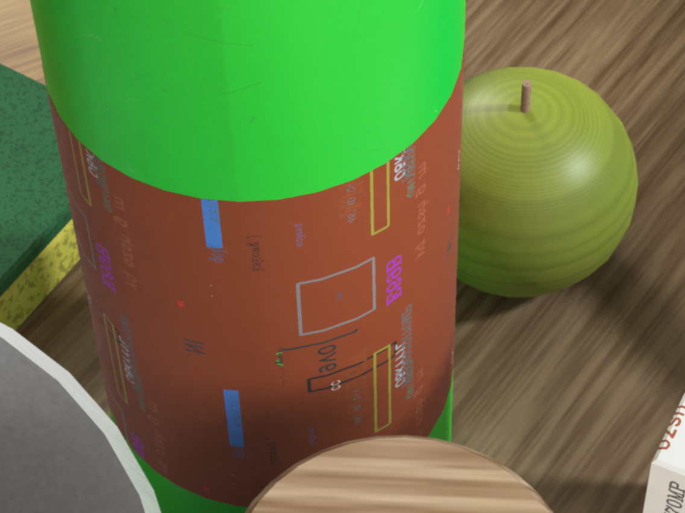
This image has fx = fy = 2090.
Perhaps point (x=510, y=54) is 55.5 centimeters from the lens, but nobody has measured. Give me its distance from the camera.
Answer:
Roughly 64.6 centimeters from the viewpoint.
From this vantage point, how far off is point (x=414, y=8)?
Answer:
Close to 38.9 centimeters.
